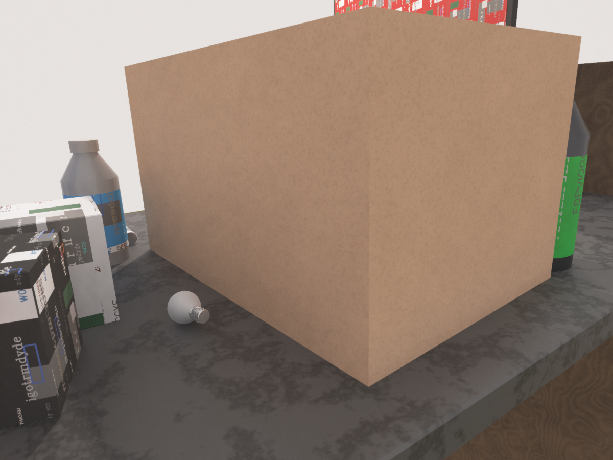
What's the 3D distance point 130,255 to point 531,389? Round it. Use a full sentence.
A string stretched from point 130,255 to point 531,389 would measure 0.45 m.

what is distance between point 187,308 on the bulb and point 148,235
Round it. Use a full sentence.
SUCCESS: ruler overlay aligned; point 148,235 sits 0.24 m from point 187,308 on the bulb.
The straight-line distance between point 187,308 on the bulb and point 148,235 is 0.24 m.

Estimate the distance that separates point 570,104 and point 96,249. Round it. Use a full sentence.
The 3D distance between point 570,104 and point 96,249 comes to 0.43 m.

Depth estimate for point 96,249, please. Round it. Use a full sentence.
Point 96,249 has a depth from the camera of 0.37 m.

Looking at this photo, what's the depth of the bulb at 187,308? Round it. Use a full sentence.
The bulb at 187,308 has a depth from the camera of 0.37 m.

